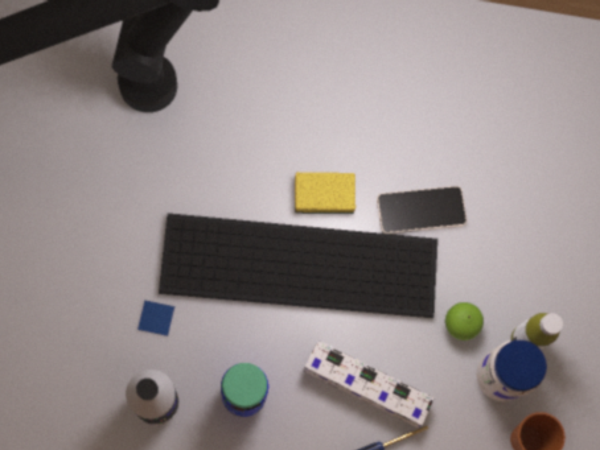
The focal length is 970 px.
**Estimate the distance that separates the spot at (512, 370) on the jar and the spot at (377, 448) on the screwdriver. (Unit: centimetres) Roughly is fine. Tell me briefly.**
Approximately 24 cm.

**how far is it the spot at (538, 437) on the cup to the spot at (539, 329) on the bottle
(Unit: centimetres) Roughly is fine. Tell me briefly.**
Just about 19 cm.

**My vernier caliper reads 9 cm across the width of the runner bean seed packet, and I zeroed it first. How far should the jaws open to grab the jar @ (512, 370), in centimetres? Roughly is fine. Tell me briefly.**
Around 8 cm, I'd say.

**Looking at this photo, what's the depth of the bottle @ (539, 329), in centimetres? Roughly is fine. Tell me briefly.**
Approximately 144 cm.

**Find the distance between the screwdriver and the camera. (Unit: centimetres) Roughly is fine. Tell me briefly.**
Its depth is about 148 cm.

